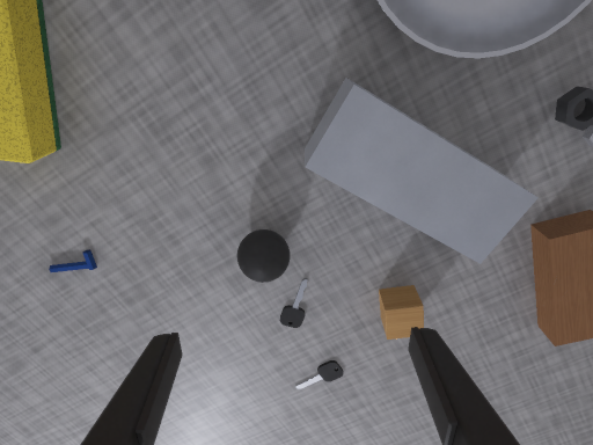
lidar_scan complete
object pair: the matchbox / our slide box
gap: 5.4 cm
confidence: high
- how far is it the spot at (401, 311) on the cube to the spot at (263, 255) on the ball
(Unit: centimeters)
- Approx. 12.6 cm.
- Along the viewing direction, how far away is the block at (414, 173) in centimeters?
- Approx. 26.7 cm.
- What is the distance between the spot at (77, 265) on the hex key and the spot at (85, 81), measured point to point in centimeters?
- Approx. 15.5 cm.
